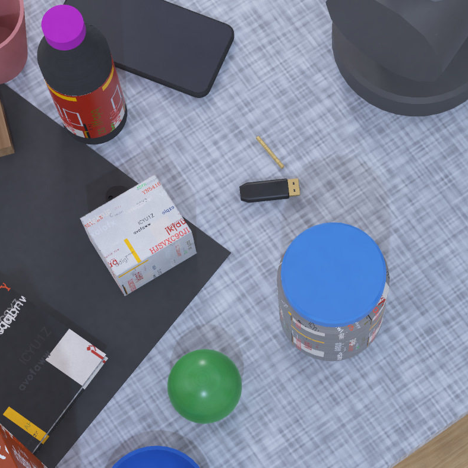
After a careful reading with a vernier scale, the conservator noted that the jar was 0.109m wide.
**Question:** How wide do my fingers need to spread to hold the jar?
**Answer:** 0.109m wide.

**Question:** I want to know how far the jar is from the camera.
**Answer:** That's 1.459m.

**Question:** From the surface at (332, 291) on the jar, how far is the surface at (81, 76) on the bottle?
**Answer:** Straight line: 0.329m.

